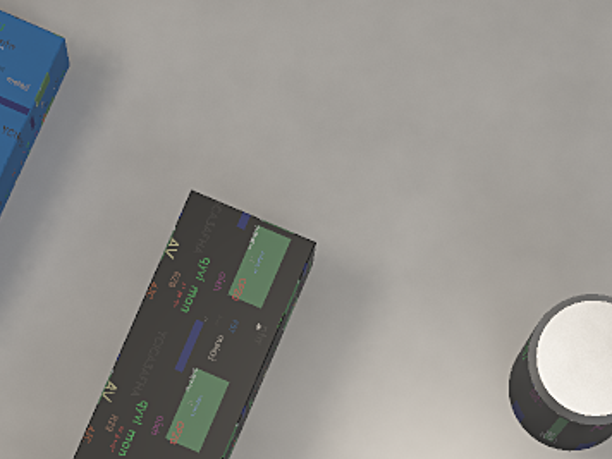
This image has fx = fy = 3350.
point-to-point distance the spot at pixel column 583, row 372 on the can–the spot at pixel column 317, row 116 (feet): 0.8
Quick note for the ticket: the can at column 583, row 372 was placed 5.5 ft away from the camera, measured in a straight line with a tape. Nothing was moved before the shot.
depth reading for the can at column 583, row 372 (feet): 5.5
